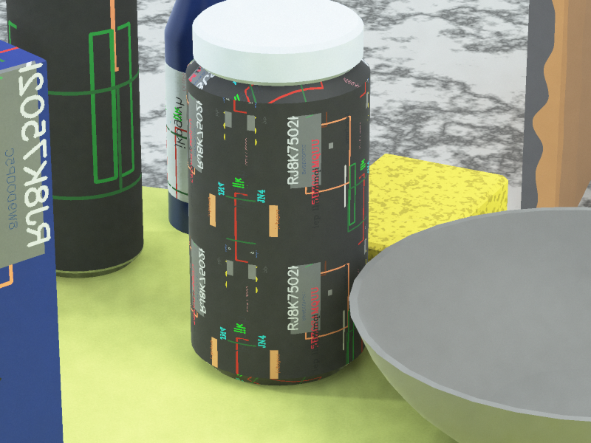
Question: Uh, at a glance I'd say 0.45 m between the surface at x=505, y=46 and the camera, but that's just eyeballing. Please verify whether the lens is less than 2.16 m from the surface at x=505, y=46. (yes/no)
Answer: No

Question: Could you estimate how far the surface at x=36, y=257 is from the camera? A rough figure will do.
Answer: 0.74 m

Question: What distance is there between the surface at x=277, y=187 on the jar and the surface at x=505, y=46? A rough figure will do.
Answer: 2.62 m

